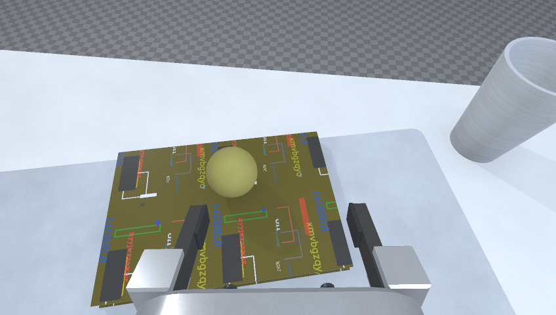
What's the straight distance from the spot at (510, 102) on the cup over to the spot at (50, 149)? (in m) ~0.392 m
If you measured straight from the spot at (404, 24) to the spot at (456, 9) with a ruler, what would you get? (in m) ~0.344 m
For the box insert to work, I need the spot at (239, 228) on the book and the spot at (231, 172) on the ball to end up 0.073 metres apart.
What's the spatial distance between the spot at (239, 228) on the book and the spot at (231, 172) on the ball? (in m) ~0.047 m
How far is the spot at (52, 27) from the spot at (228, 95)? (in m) ~1.57 m
